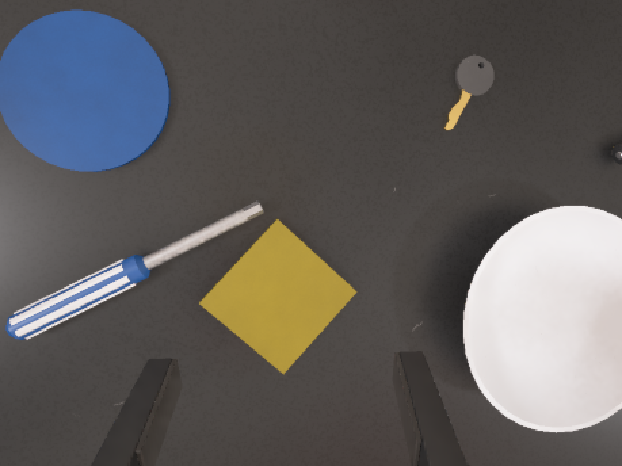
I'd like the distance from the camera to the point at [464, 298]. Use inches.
10.8
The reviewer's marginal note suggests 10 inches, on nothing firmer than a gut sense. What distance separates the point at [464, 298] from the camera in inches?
10.8
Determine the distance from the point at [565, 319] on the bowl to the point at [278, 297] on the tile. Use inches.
7.6
